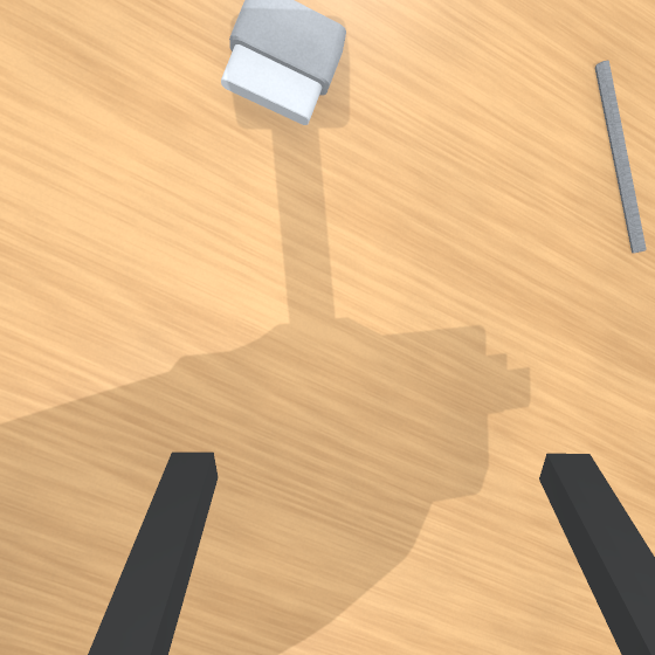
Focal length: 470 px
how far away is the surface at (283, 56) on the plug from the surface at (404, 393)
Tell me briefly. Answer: Around 0.111 metres.
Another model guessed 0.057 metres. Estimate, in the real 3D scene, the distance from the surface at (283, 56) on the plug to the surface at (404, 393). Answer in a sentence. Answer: My estimate is 0.111 metres.
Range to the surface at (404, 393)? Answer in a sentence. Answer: It's about 0.159 metres away.
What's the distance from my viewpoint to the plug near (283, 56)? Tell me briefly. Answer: Close to 0.141 metres.
